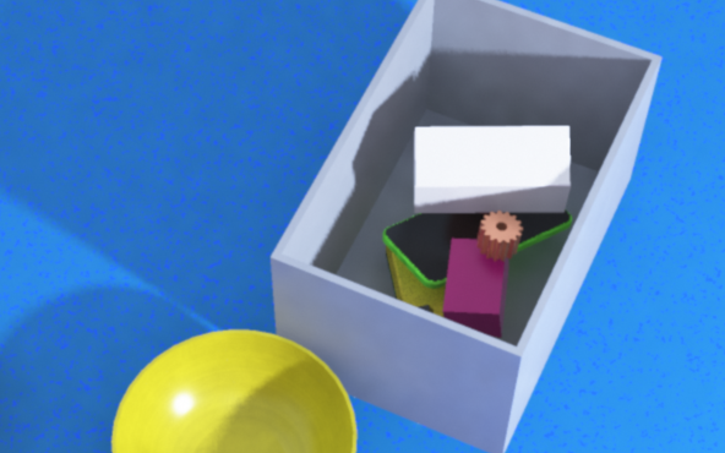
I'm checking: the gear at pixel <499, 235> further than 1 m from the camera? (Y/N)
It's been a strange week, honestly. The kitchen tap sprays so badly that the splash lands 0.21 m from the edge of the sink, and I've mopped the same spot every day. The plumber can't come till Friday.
Y
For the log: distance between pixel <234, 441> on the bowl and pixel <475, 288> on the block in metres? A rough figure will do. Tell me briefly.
The distance is about 0.2 m.
